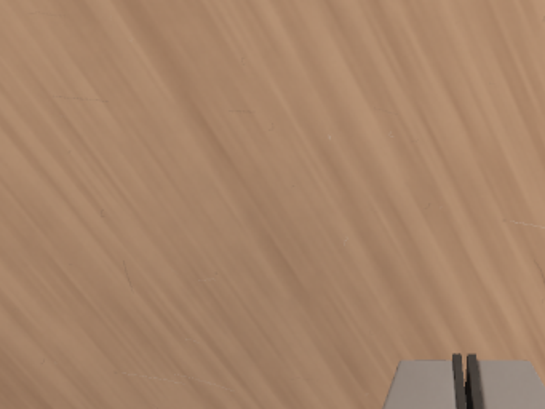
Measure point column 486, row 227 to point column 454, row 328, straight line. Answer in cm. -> Around 5 centimetres.
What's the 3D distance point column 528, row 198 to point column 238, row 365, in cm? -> Around 14.1 centimetres.
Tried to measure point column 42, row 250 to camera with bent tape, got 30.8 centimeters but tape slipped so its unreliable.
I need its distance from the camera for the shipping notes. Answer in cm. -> Around 33.2 centimetres.
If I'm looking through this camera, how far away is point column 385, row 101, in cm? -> Around 28 centimetres.
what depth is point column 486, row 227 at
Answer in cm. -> Around 30.1 centimetres.
